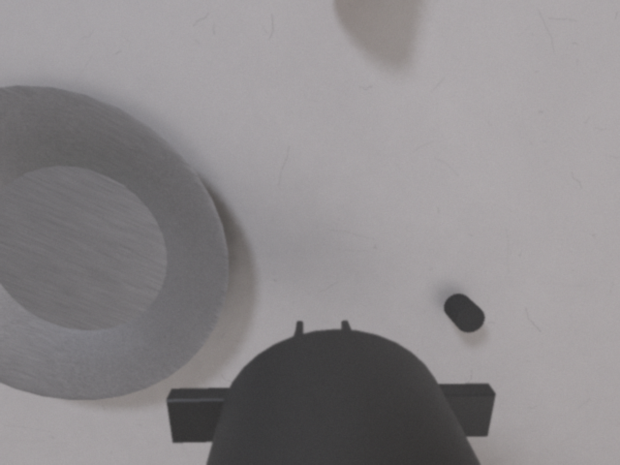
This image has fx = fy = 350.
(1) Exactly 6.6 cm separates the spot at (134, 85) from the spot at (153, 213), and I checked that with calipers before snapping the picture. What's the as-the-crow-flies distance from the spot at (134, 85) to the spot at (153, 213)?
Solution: 6.6 cm
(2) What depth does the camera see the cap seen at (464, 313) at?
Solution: about 20.5 cm
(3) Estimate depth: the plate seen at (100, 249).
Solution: about 19.6 cm
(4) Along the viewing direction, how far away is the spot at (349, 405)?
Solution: about 7.5 cm
